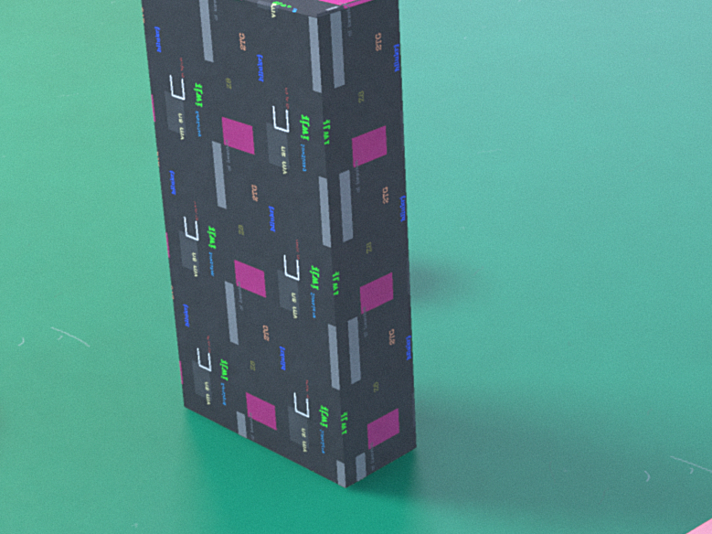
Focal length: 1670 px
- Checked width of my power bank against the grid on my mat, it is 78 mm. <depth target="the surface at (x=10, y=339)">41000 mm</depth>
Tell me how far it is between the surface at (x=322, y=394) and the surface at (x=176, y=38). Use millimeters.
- 129 mm.
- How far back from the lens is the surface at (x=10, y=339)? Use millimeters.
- 41000 mm can't be right. It looks like about 694 mm.
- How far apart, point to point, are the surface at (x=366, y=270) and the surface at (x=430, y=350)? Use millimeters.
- 121 mm.
